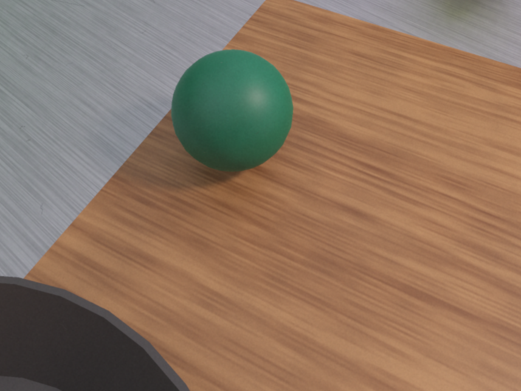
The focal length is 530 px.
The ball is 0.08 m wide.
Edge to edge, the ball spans 0.08 m.
